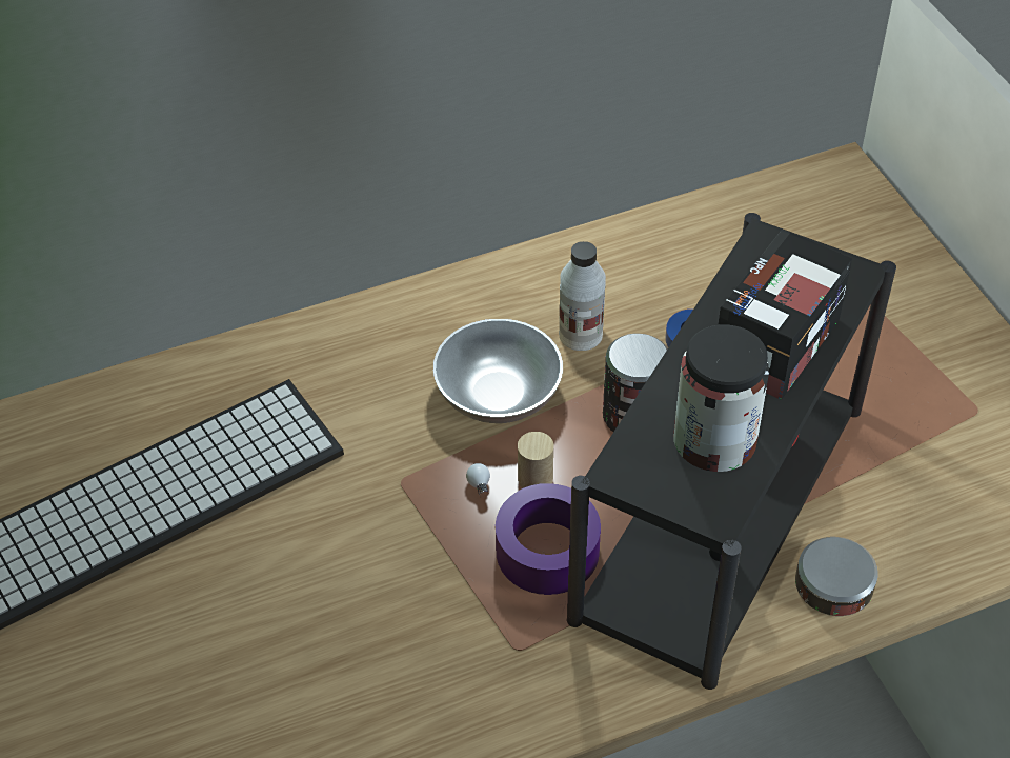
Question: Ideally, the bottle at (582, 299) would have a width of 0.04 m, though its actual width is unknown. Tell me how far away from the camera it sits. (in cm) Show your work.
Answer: True size ≈ 5.3 cm
Edge pixels: (559, 295), (603, 296)
Size in pixels = √((603 − 559)² + (296 − 295)²) = 44 px
Focal length ≈ 1640 px
Distance from the camera = focal length × true size / size in pixels = 1640 × 5.3 / 44 = 197.5 cm
